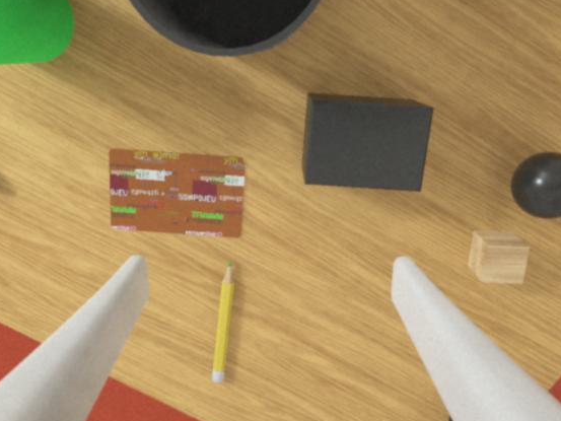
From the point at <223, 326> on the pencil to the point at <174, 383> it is 6.5 cm.
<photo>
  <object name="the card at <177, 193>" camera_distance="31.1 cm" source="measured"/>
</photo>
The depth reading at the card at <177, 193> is 31.1 cm.
